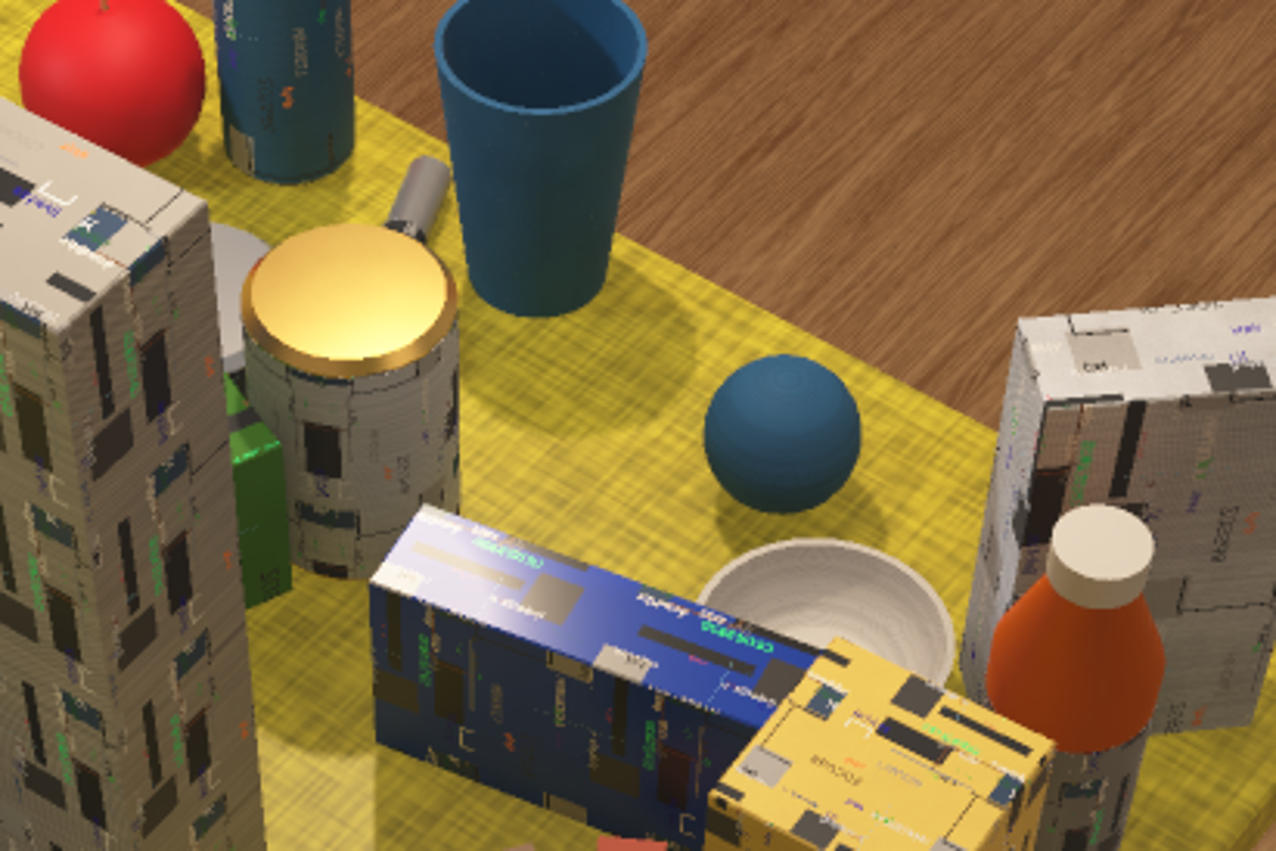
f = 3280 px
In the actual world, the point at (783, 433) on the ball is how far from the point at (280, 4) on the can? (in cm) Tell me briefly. Roughly 26 centimetres in a straight line.
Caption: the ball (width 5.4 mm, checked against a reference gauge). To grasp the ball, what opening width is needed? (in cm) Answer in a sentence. About 5.4 centimetres, going by the photo. Is 5.4 mm a typo?
